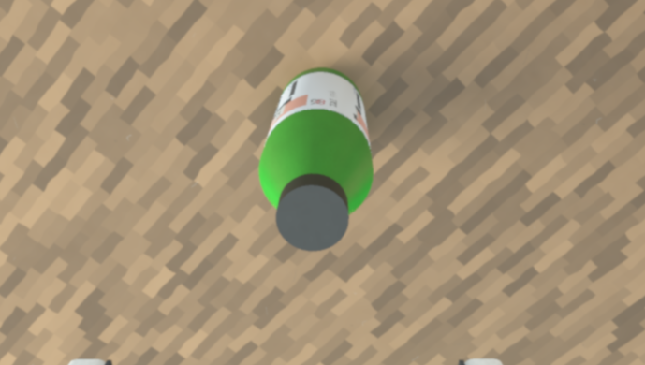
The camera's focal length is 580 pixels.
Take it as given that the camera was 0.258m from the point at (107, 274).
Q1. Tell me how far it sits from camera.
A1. 0.258m

